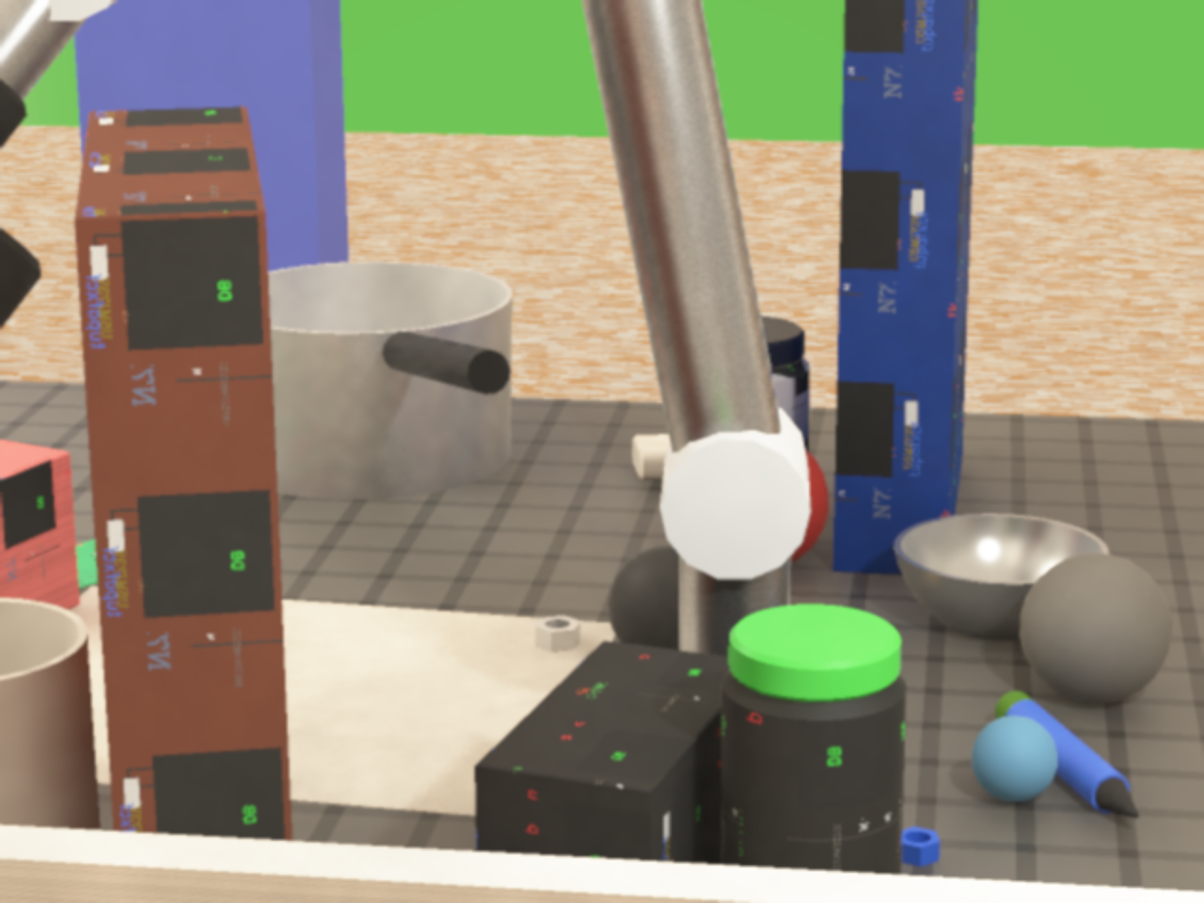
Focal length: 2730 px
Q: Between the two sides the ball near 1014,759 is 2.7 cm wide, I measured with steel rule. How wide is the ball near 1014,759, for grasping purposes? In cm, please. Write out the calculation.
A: Physical span = 2.7 cm (your figure)
So the width is 2.7 cm.
